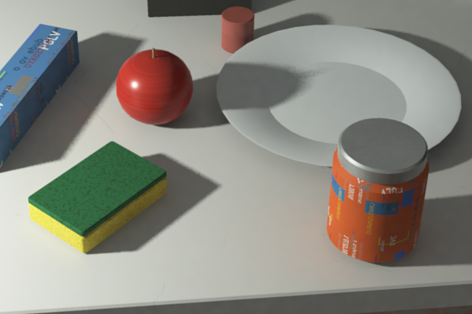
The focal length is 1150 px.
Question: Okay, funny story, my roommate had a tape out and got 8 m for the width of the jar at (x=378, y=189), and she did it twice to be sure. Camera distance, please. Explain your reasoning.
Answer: 8 m can't be right, so I'll go by the picture.
Actual span: about 7.6 cm
Edge pixels: (330, 185), (425, 194)
Span in pixels = sqrt((425 - 330)^2 + (194 - 185)^2) = 95 px
Distance from the camera = focal length * actual span / span in pixels = 1150 * 7.6 / 95 = 92.0 cm
